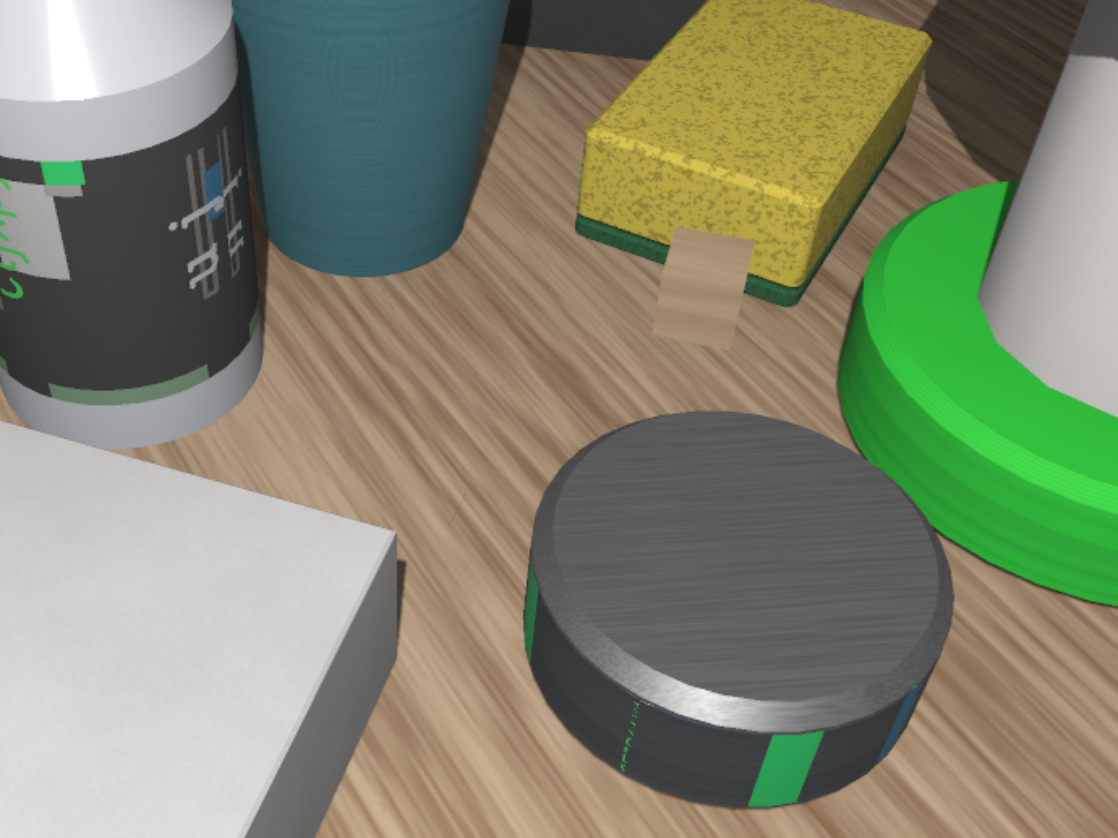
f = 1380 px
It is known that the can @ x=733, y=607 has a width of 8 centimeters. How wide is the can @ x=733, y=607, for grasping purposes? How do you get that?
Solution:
Real size = 8.0 cm (as stated)
So the width is 8.0 cm.
